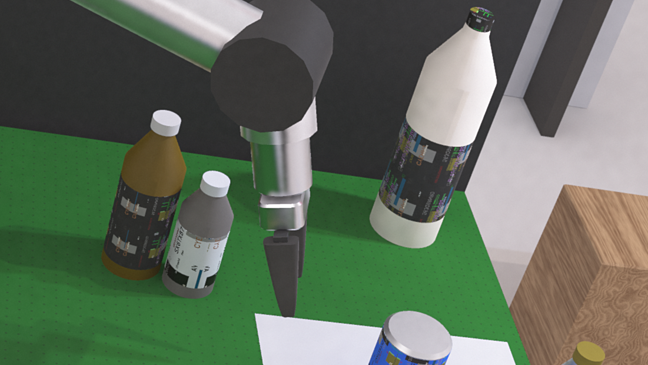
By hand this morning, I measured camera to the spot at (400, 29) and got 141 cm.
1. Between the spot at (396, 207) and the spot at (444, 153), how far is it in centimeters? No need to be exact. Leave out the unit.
8
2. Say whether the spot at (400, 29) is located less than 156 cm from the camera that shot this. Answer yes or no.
yes
